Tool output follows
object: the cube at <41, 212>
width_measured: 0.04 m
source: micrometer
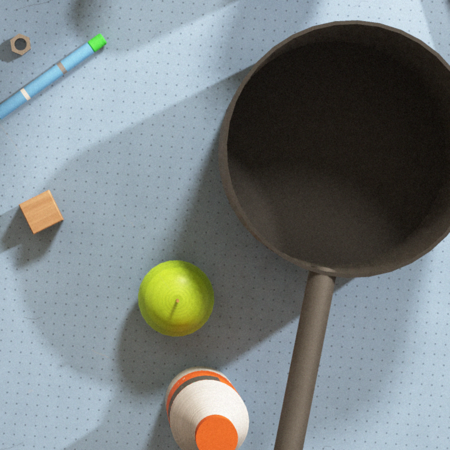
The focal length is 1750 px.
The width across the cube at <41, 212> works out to 0.04 m.
